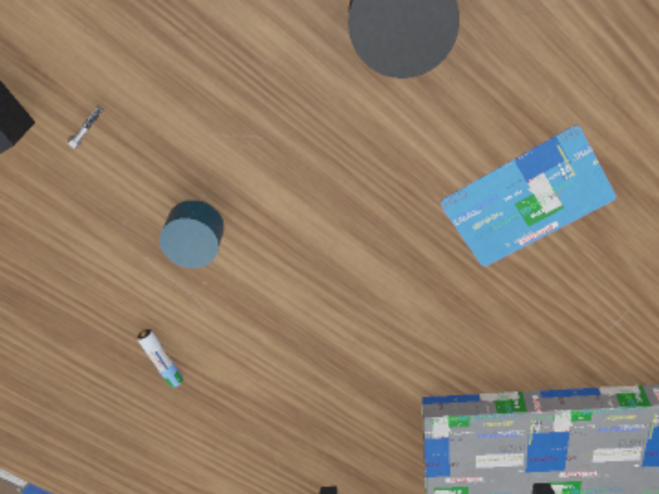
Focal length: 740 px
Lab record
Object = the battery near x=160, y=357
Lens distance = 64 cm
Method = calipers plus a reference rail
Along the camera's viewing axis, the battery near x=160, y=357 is 64 cm out.
